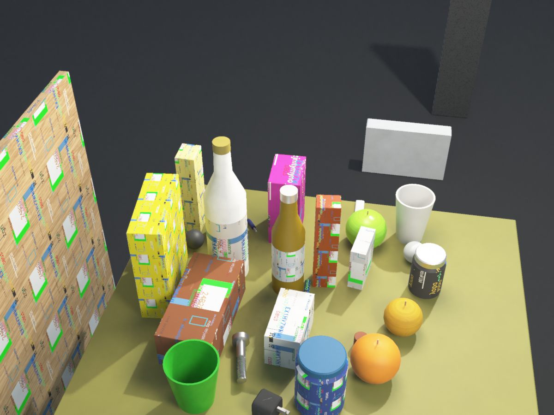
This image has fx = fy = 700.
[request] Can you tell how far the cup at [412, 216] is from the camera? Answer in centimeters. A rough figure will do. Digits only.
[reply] 135
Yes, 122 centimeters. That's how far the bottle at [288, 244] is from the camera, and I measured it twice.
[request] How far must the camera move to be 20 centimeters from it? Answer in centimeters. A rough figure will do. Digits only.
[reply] 102
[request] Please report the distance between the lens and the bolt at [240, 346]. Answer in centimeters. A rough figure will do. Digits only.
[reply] 119
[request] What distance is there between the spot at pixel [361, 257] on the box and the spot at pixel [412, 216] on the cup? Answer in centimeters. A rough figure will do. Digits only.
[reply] 16
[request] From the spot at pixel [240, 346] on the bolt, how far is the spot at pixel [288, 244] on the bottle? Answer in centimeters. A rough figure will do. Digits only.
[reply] 19
